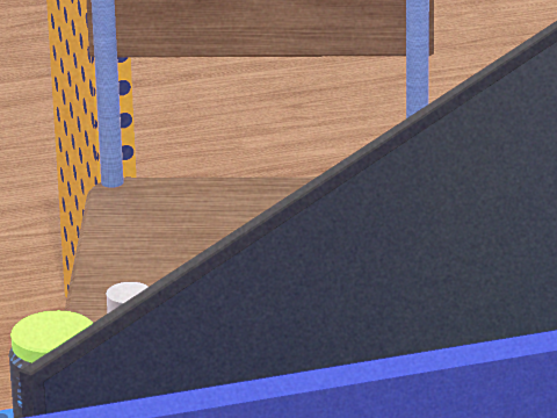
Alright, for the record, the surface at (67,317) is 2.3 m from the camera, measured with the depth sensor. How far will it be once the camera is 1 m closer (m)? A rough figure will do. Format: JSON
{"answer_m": 1.3}
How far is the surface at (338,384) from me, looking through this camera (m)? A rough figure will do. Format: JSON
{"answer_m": 1.5}
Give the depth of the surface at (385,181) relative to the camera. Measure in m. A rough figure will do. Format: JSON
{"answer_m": 1.7}
